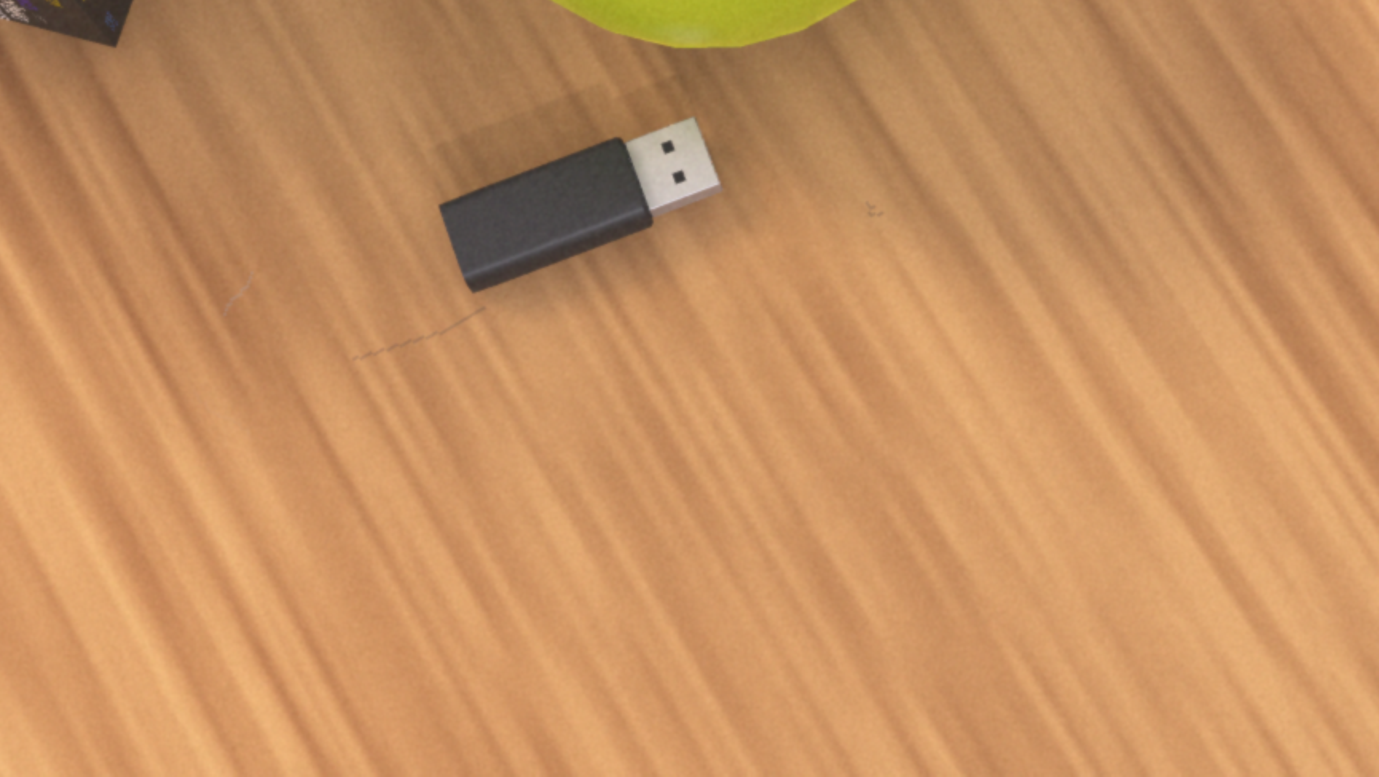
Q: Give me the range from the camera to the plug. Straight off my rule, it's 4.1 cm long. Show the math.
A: Actual size ≈ 4.1 cm (your figure)
Endpoints: (453, 250), (708, 153)
Size in the image = √((708 - 453)² + (250 - 153)²) = 273 px
Focal length ≈ 3440 px
Depth = focal length · actual size / size in the image = 3440 · 4.1 / 273 = 51.7 cm
